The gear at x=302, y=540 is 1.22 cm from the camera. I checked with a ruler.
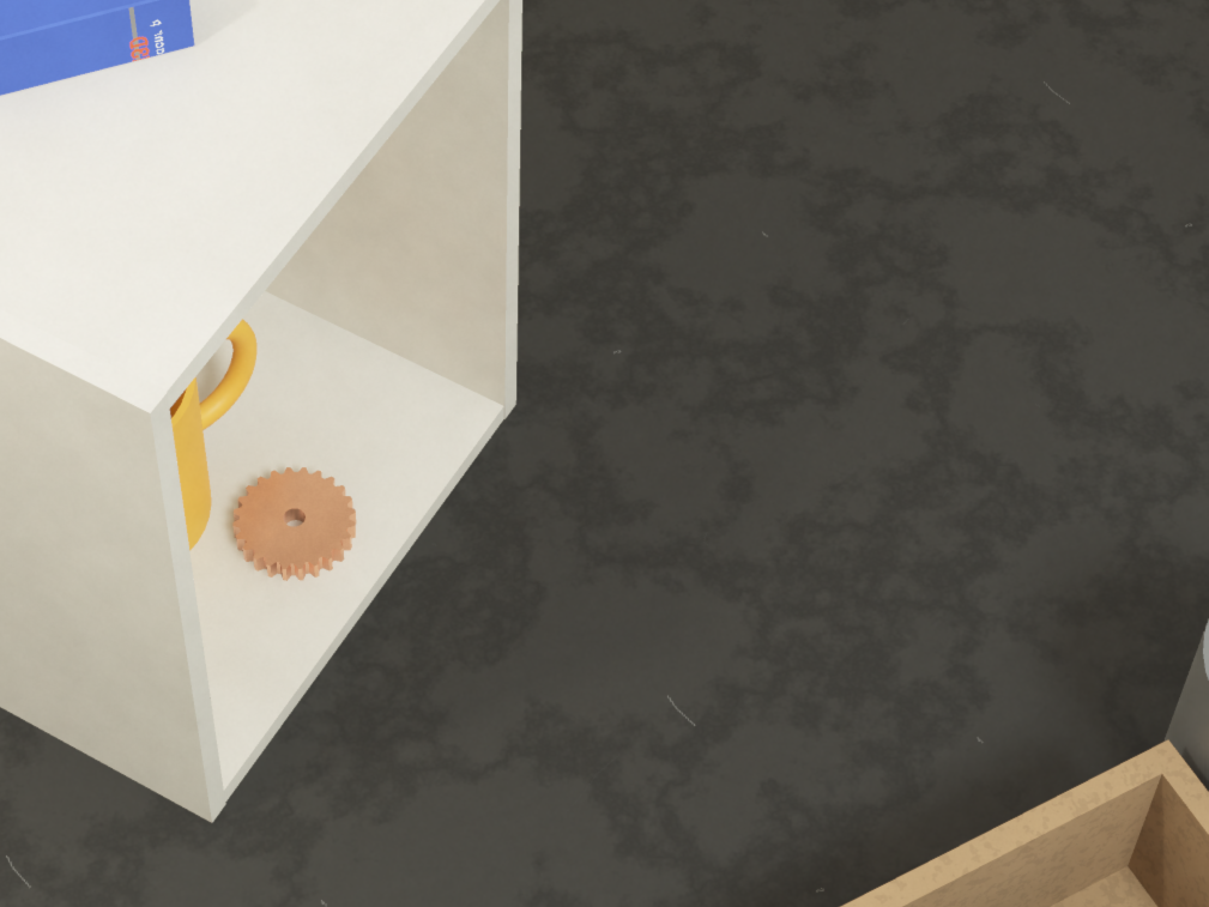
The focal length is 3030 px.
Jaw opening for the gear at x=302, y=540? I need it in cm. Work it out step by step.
1.22 cm can't be right, so I'll go by the picture.
Distance from the camera ≈ 121.8 cm
Edge pixels: (233, 524), (355, 524)
Size in the image = 355 - 233 = 122 px
Real size = distance from the camera · size in the image / focal length = 121.8 · 122 / 3030 = 4.9 cm
